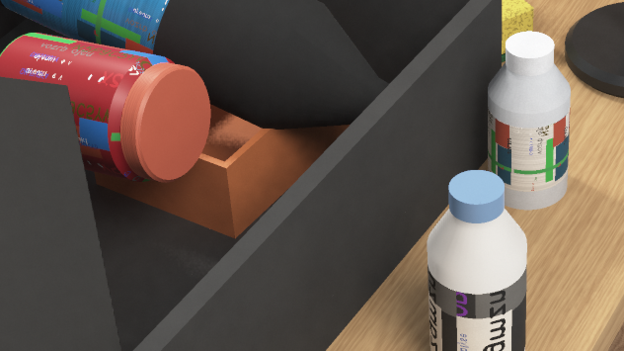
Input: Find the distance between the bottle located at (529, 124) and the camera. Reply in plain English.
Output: In camera coordinates, the bottle located at (529, 124) has a depth of 41.7 inches.
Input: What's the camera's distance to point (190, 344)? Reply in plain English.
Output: The scene depth at point (190, 344) is 34.1 inches.
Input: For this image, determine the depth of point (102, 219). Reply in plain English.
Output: The scene depth at point (102, 219) is 44 inches.
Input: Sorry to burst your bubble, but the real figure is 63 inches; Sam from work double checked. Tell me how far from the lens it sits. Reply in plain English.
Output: The camera is separated from point (102, 219) by 63 inches.
